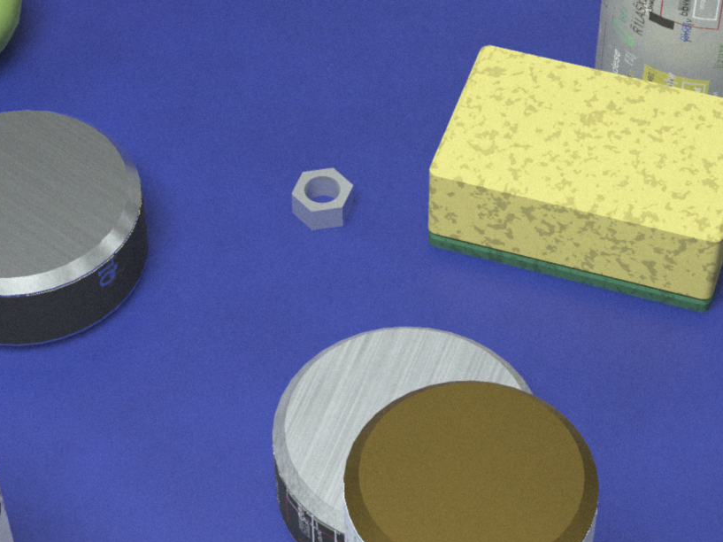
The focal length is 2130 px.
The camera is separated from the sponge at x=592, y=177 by 0.721 metres.
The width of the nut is 0.021 metres.
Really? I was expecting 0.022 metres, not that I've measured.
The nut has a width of 0.021 metres.
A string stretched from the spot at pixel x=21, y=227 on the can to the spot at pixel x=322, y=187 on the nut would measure 0.114 metres.
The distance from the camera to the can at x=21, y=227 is 0.716 metres.
